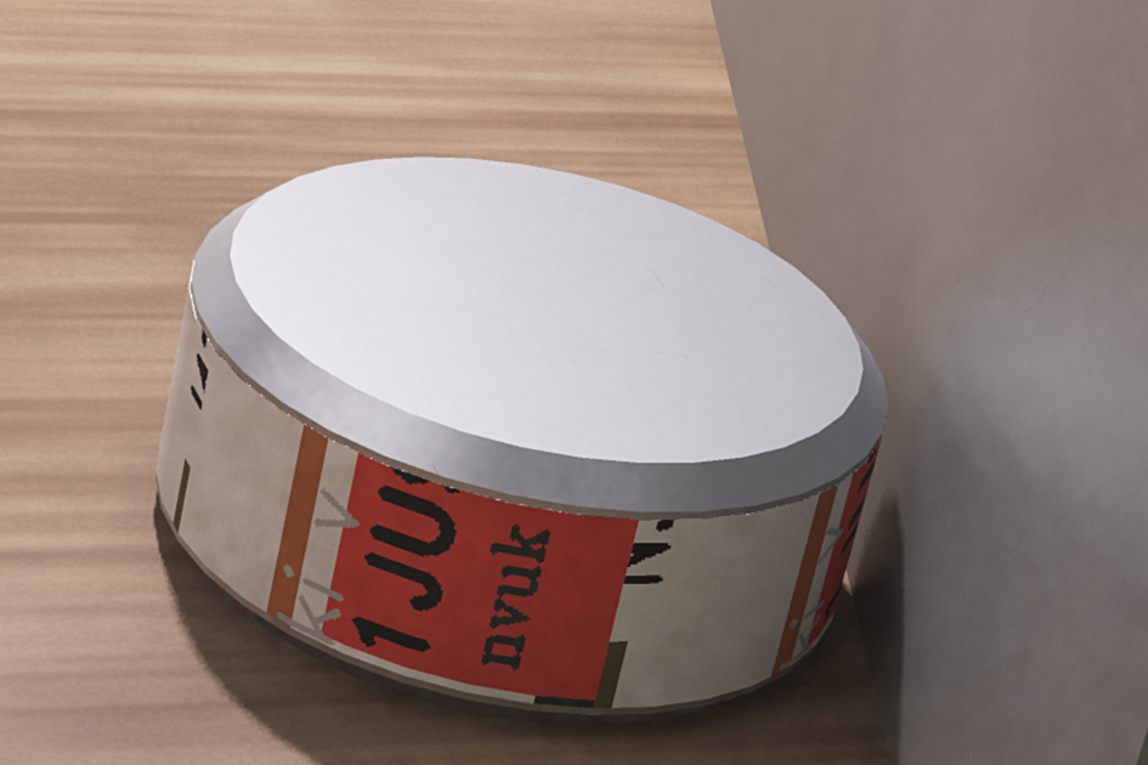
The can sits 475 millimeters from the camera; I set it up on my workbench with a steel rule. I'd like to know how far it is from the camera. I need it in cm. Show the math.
Distance from the camera: about 47.5 cm, as given
So the depth is 47.5 cm.
